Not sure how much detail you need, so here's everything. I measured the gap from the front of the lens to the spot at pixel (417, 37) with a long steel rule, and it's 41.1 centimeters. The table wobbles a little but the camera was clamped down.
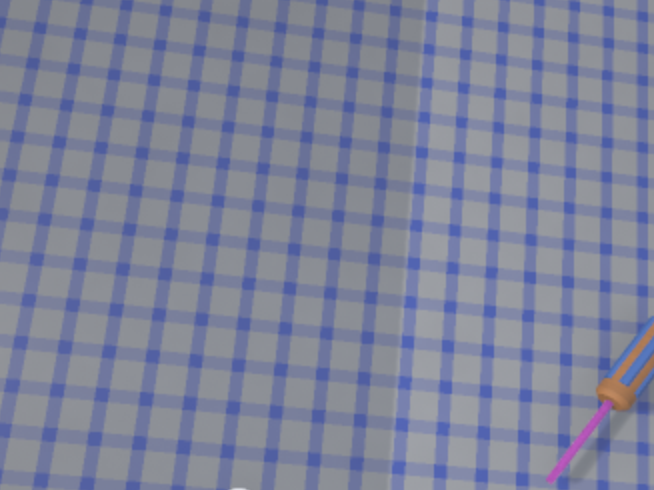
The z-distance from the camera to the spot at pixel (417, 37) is 41.1 centimeters.
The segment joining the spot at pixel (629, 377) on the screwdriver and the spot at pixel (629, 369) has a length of 0.6 centimeters.
